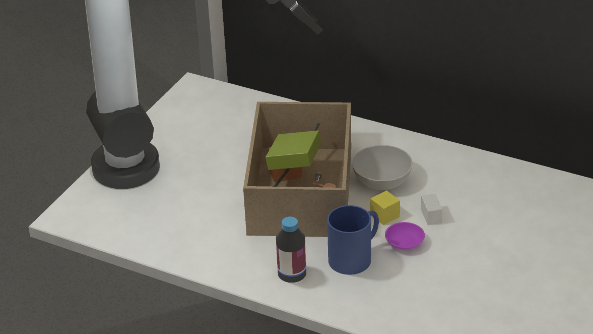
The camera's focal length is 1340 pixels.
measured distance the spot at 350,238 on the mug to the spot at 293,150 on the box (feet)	1
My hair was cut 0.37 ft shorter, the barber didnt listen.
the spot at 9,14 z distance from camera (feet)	17
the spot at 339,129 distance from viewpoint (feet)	9
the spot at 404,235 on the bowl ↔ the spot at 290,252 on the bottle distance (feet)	1
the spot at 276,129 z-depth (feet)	9
